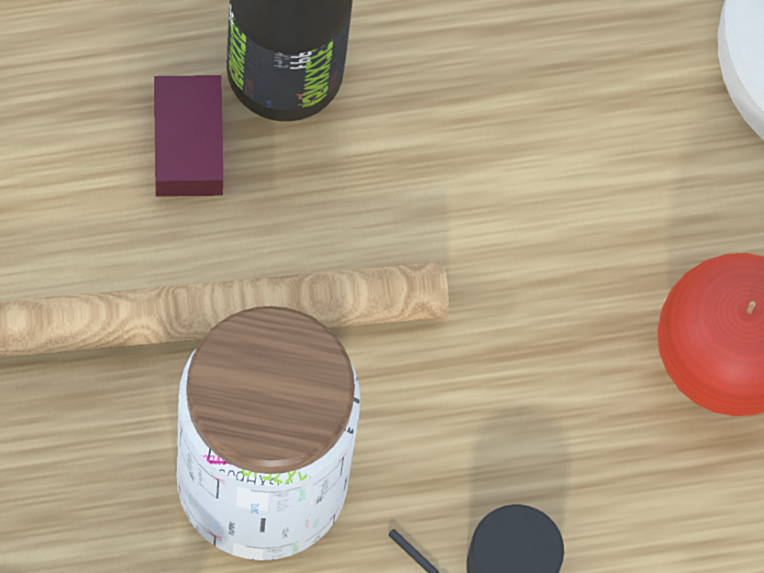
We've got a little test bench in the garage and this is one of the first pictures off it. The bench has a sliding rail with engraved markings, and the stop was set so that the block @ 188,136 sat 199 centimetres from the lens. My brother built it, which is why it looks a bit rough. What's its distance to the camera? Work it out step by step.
Distance from the camera ≈ 199.0 cm (your figure)
There's nothing to calculate: the depth is 199.0 cm.
